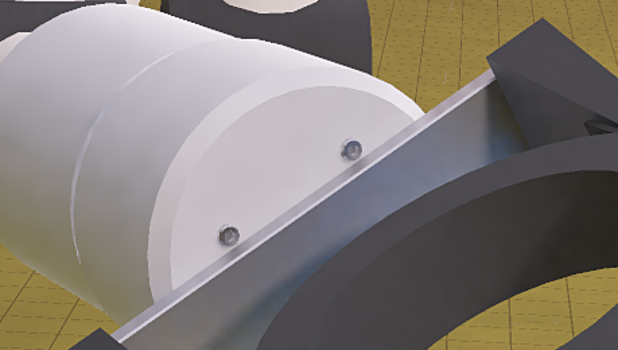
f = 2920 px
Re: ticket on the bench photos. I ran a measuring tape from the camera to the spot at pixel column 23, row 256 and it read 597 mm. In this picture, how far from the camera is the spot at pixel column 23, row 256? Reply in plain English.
597 mm, as you mentioned.
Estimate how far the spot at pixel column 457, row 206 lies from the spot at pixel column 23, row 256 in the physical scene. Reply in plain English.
137 mm
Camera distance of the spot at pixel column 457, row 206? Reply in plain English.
The depth is 488 mm.
